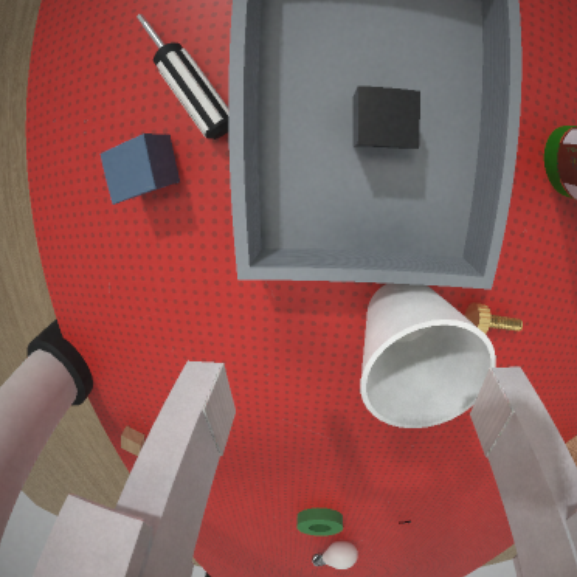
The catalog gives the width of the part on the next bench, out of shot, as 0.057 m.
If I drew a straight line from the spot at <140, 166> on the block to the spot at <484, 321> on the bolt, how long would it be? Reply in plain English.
Straight-line distance, the spot at <140, 166> on the block to the spot at <484, 321> on the bolt: 0.241 m.
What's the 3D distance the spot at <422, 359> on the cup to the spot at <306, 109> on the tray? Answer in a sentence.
Going straight from the spot at <422, 359> on the cup to the spot at <306, 109> on the tray covers 0.181 m.
